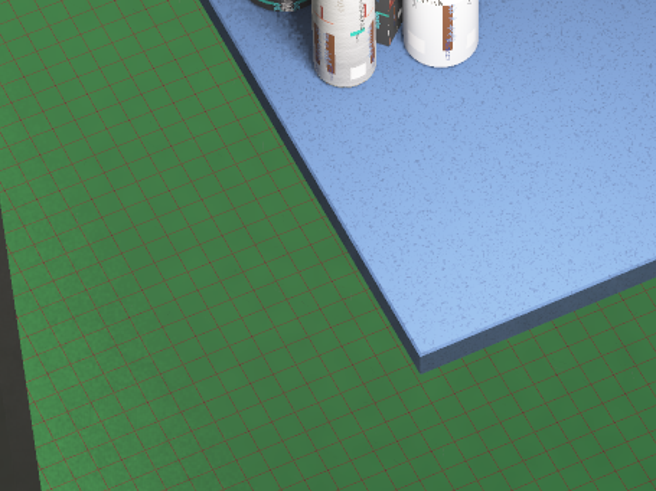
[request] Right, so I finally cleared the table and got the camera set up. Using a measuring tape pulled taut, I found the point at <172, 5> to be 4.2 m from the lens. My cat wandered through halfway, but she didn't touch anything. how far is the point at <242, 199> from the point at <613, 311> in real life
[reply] Straight line: 0.35 m.
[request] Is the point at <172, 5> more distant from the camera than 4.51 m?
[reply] Nope.
